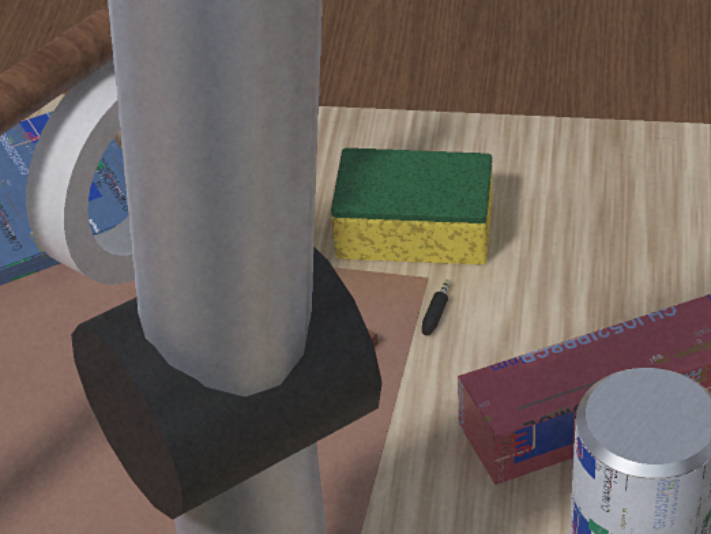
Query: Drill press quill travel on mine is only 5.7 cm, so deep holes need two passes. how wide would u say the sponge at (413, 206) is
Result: ~9 cm
